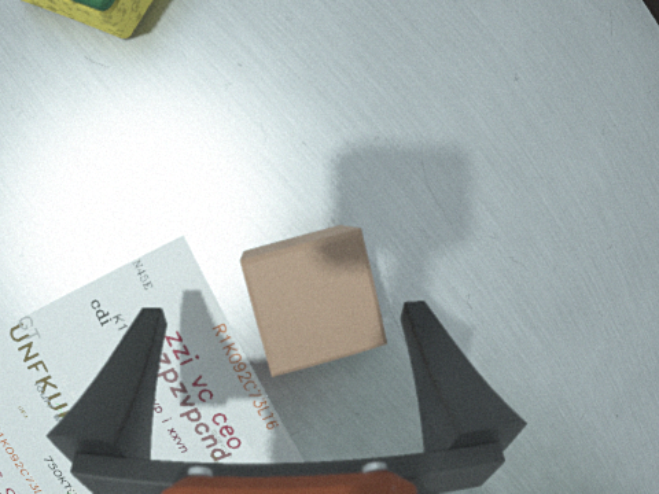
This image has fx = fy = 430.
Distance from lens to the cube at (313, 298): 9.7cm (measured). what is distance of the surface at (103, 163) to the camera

About 11.3cm.

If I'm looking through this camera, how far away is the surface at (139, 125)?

About 11.4cm.

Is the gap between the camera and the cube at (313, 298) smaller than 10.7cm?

Yes.

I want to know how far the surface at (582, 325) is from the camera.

About 14.4cm.

